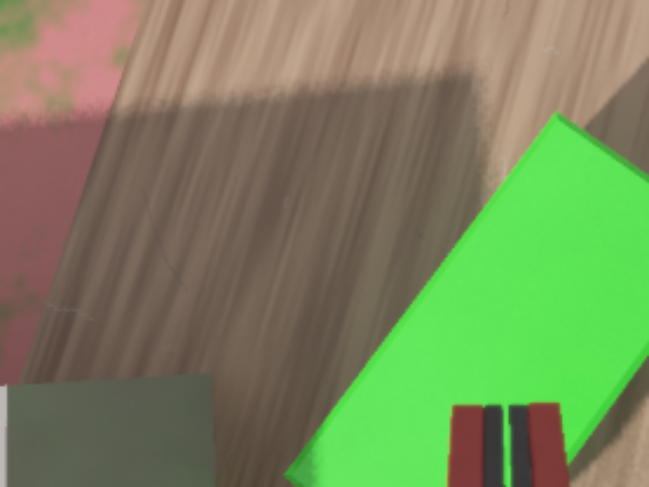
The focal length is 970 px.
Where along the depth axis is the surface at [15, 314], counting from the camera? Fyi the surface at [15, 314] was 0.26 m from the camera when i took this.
The stated value is 0.26 m.
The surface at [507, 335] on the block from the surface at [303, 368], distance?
0.066 m
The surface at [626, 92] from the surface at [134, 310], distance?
0.131 m
